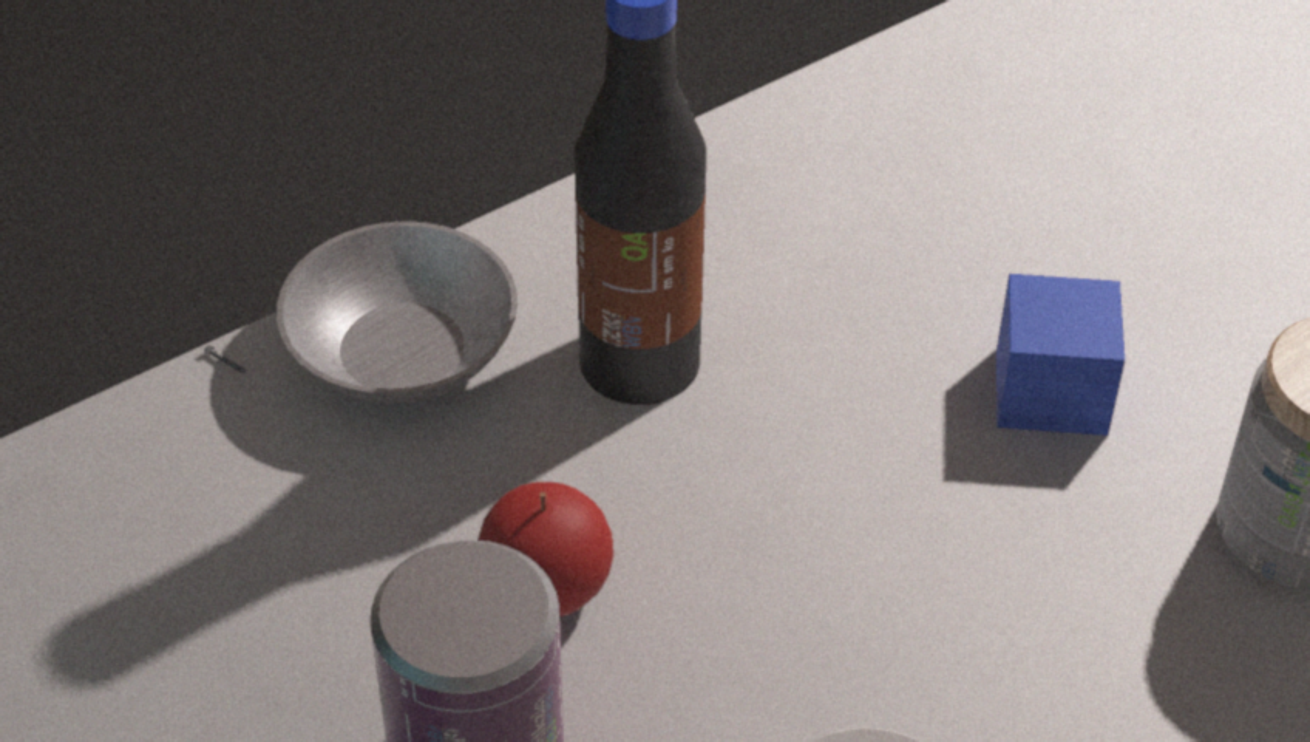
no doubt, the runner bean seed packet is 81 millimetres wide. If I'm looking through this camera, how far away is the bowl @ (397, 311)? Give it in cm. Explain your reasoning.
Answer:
True size ~ 11.5 cm
Endpoints: (277, 312), (515, 312)
Apparent size = 515 - 277 = 238 px
Focal length ~ 2330 px
Distance from the camera = focal length * true size / apparent size = 2330 * 11.5 / 238 = 112.6 cm
